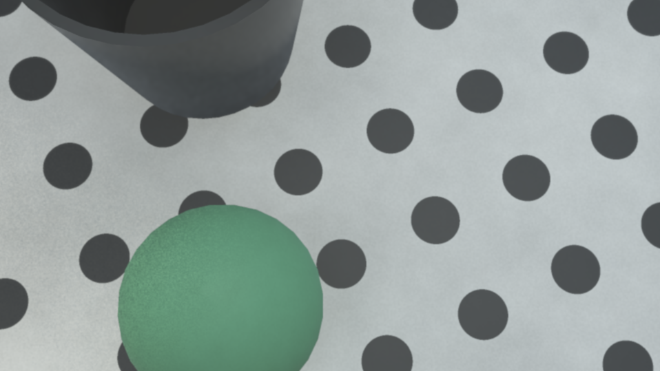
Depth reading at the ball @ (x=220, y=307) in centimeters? around 23.1 centimetres
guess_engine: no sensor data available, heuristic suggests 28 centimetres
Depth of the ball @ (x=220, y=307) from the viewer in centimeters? around 23.1 centimetres
